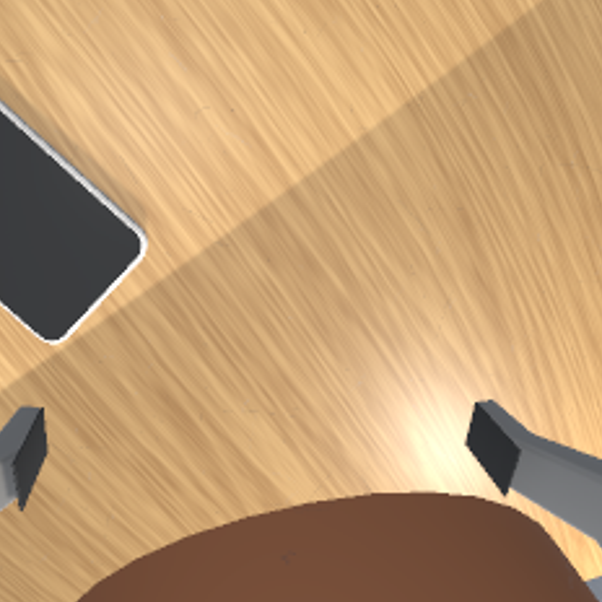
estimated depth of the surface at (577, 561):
372mm
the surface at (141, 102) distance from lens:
212mm
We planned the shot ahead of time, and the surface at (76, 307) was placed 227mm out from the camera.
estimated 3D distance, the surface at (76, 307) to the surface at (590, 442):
318mm
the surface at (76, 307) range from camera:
227mm
